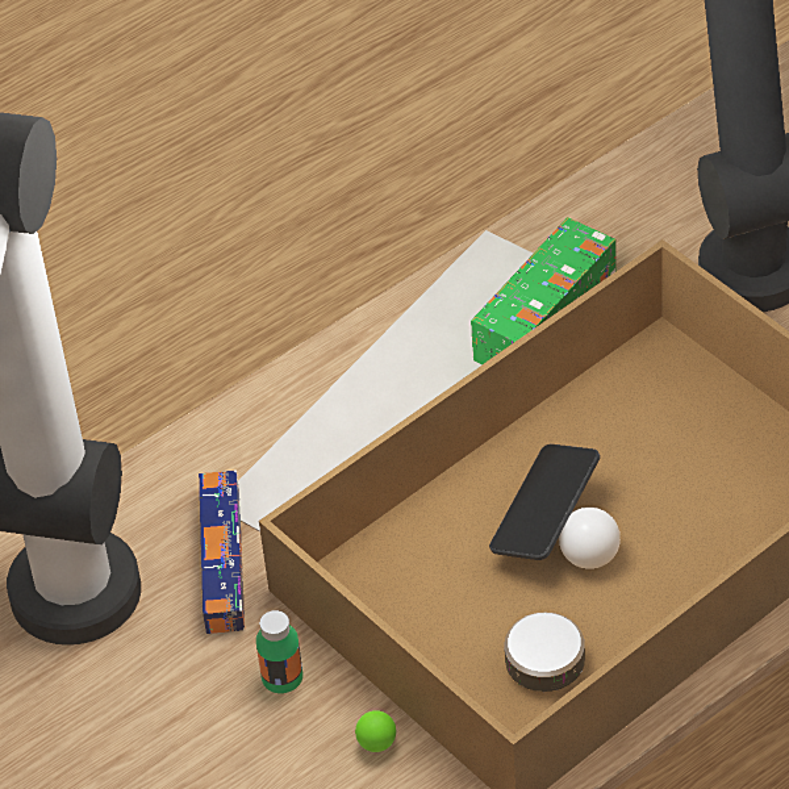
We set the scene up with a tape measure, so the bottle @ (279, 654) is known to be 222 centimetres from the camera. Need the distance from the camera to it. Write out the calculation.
Depth = 222.0 cm (as stated)
No estimate is needed, so the answer is 222.0 cm.
